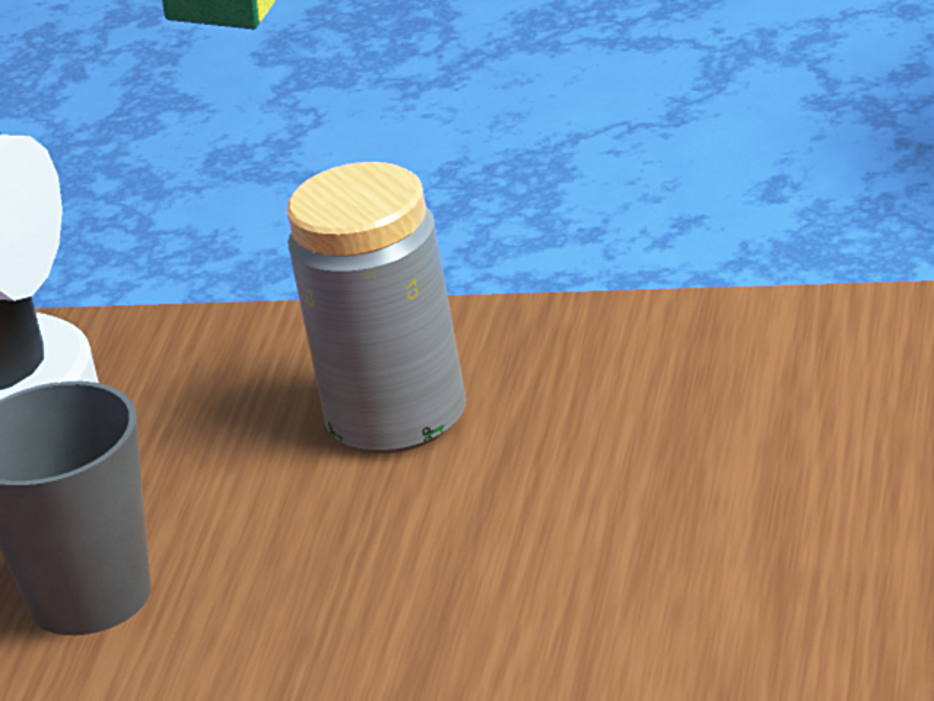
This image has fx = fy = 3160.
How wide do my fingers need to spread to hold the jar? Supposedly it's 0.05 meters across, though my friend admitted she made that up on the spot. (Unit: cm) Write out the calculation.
Distance from the camera: about 147.2 cm
Endpoints: (303, 322), (445, 293)
Span in the image = sqrt((445 - 303)^2 + (322 - 293)^2) = 145 px
True span = distance from the camera * span in the image / focal length = 147.2 * 145 / 3160 = 6.8 cm
